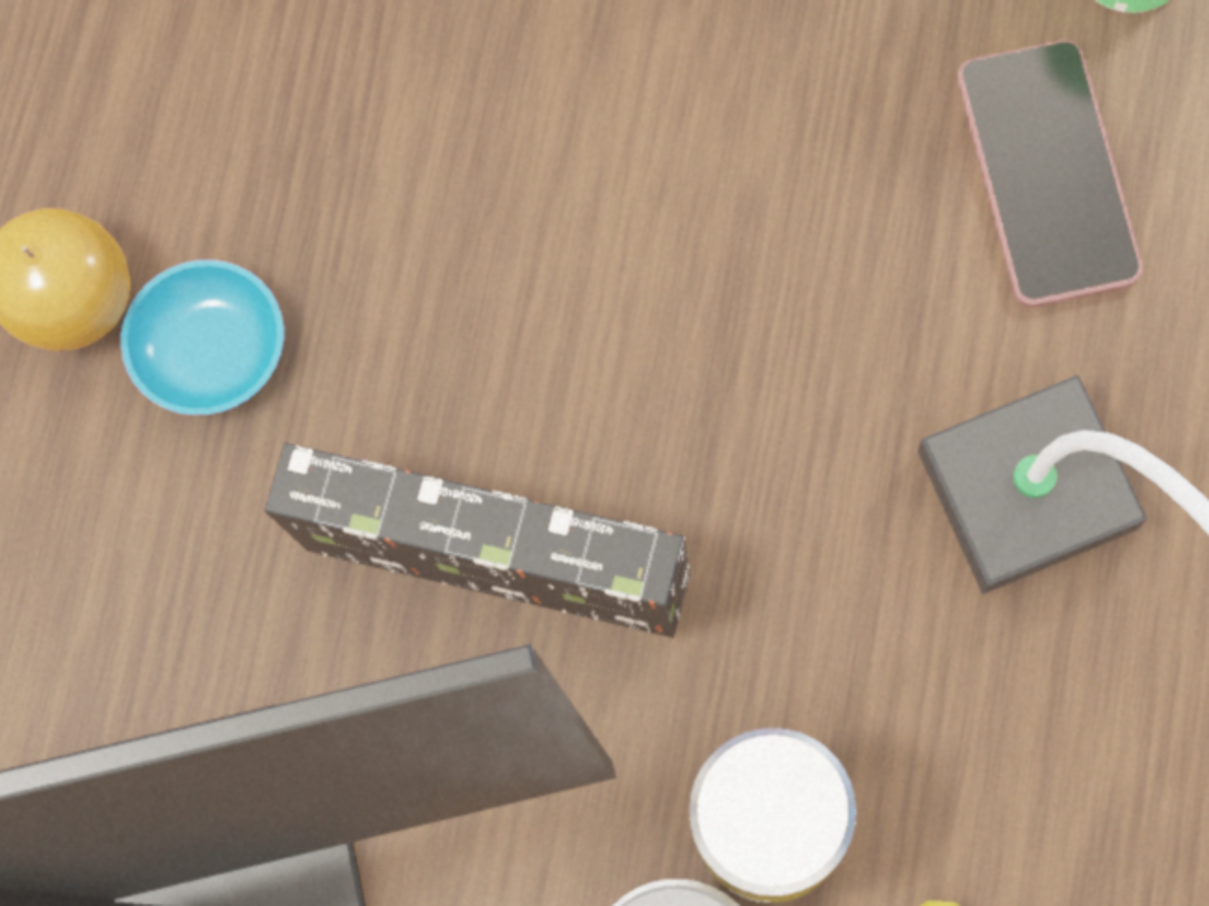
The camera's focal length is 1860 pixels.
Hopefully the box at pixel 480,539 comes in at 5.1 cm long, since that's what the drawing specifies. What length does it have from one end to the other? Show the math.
Distance from the camera ≈ 88.1 cm
Edge pixels: (270, 491), (686, 589)
Size in the image = sqrt((686 - 270)^2 + (589 - 491)^2) = 427 px
Real size = distance from the camera * size in the image / focal length = 88.1 * 427 / 1860 = 20.2 cm
